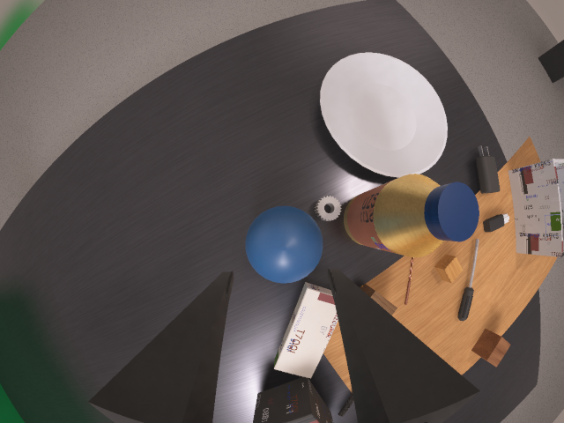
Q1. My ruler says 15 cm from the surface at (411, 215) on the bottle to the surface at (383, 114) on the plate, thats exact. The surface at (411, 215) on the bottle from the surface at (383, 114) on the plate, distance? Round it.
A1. Straight-line distance, the surface at (411, 215) on the bottle to the surface at (383, 114) on the plate: 15 cm.

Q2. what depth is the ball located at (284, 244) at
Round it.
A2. The ball located at (284, 244) has a depth from the camera of 15 cm.

